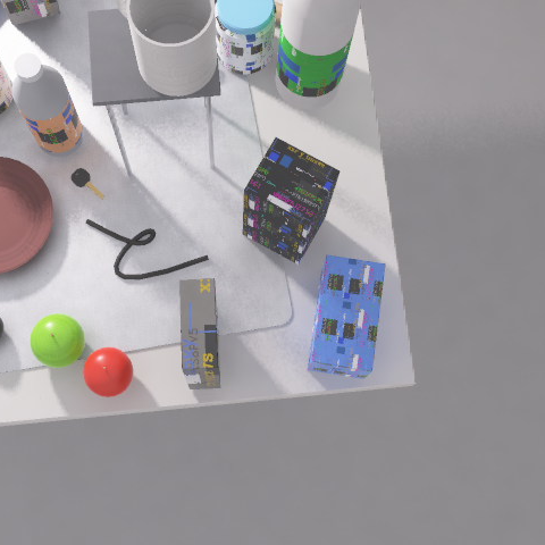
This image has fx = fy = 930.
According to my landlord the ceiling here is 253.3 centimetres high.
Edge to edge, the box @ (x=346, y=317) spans 7.5 centimetres.
